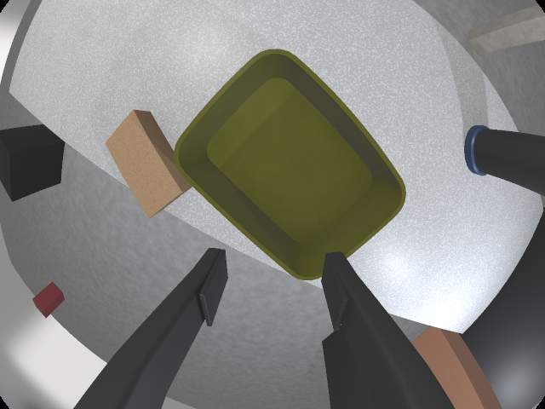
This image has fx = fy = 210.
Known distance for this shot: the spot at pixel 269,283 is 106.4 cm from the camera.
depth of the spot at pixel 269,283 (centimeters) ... 106.4
